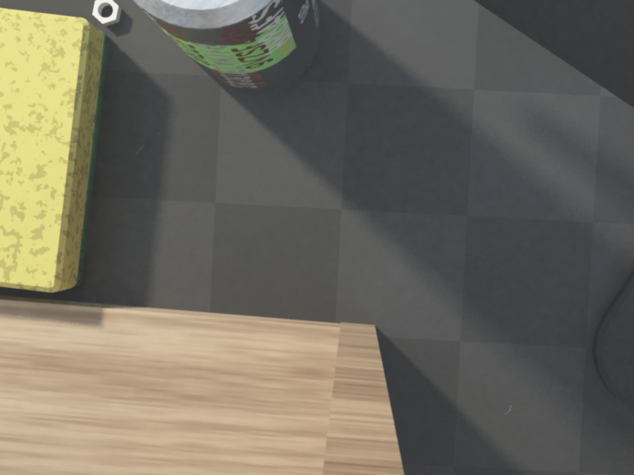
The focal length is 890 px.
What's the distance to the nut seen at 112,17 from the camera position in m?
About 0.36 m.
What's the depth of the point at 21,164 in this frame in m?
About 0.34 m.
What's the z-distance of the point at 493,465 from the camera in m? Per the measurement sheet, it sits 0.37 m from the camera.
0.37 m.
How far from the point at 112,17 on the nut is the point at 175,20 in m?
About 0.14 m.
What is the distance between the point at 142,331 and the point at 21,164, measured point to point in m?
About 0.08 m.
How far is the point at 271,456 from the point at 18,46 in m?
About 0.19 m.
